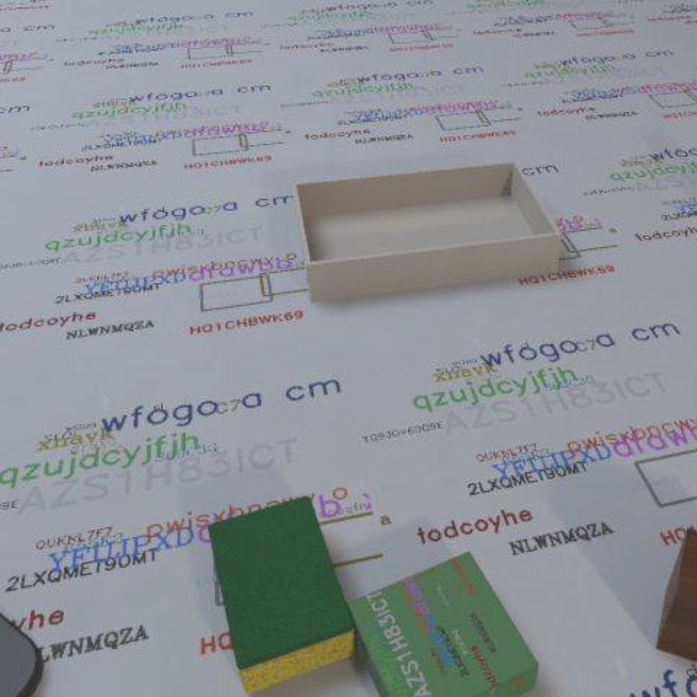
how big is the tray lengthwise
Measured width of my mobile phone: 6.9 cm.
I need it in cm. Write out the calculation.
Depth: about 77.0 cm
Edges: (300, 243), (547, 211)
Span in the image = sqrt((547 - 300)^2 + (243 - 211)^2) = 249 px
Focal length: about 790 px
Real span = depth * span in the image / focal length = 77.0 * 249 / 790 = 24.3 cm
